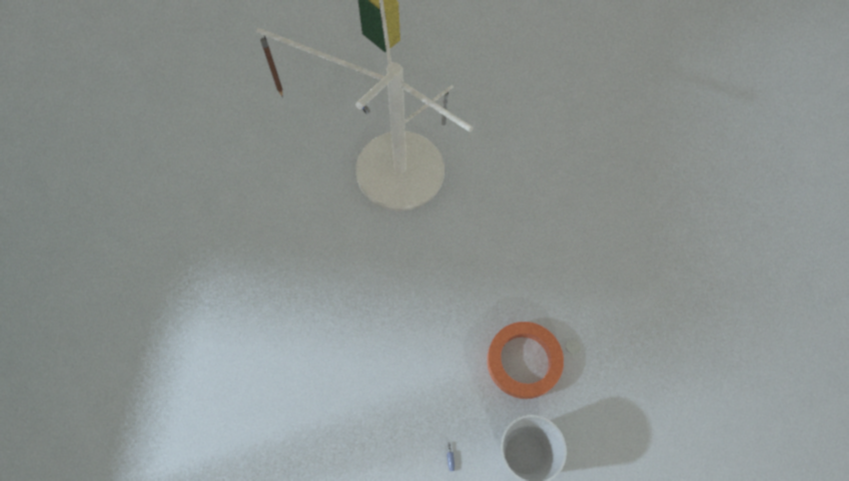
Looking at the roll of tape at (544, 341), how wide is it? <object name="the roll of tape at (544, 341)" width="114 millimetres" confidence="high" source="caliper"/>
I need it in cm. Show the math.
Real span = 11.4 cm, as given
No estimate is needed, so the answer is 11.4 cm.
